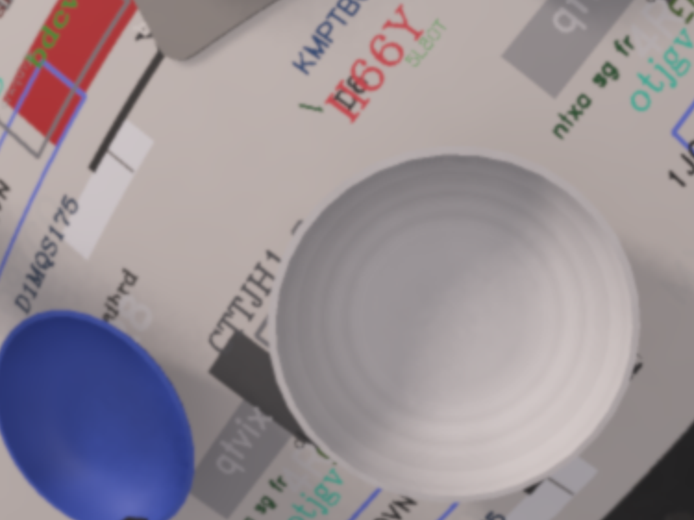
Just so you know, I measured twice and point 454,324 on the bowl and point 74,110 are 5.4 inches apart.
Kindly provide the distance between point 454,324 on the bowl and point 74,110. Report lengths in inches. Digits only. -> 5.4
